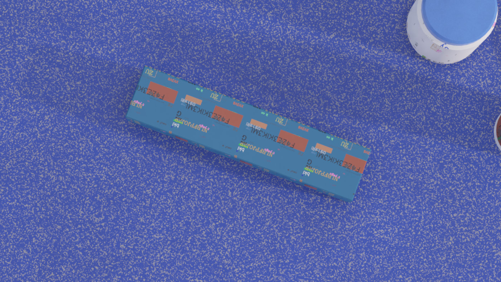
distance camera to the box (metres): 1.6
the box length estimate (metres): 0.2
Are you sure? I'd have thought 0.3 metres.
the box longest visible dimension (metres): 0.2
